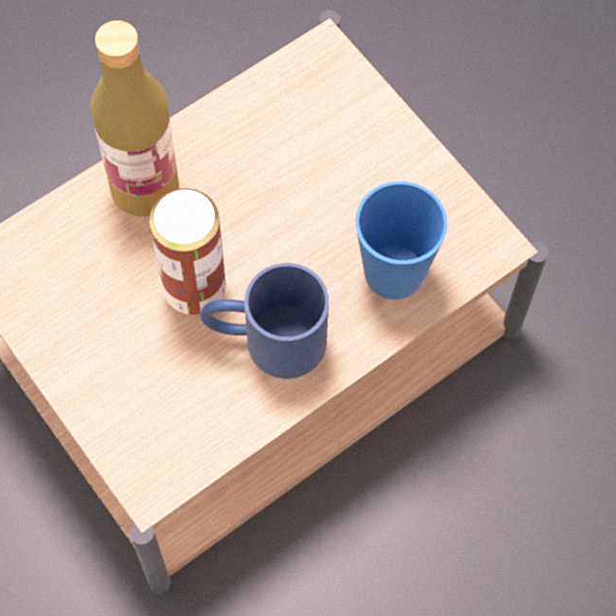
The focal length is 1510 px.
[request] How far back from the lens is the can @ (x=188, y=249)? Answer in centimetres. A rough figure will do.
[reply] 114 cm.
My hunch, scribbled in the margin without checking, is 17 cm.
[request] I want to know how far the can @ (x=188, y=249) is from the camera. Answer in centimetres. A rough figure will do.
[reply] 114 cm.
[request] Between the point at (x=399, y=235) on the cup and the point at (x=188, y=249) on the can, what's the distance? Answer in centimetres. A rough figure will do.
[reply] 21 cm.
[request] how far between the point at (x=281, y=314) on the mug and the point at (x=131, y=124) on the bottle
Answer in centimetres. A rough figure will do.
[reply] 21 cm.
